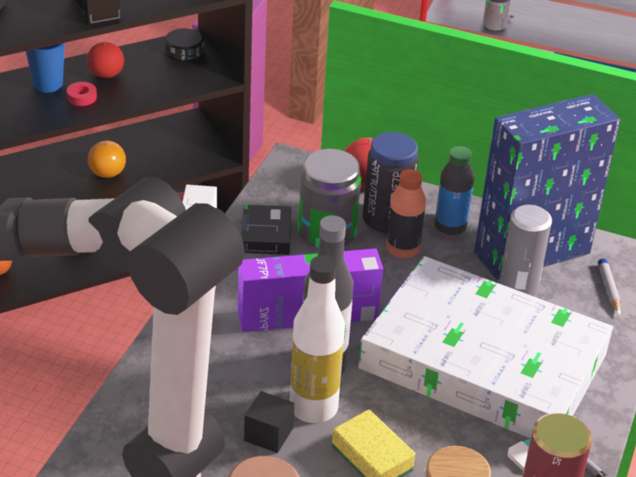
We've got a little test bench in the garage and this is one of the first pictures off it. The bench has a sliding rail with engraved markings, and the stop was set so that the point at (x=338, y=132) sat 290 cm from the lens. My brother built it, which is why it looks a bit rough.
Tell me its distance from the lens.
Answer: 290 cm.
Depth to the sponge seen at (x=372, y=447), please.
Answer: 198 cm.
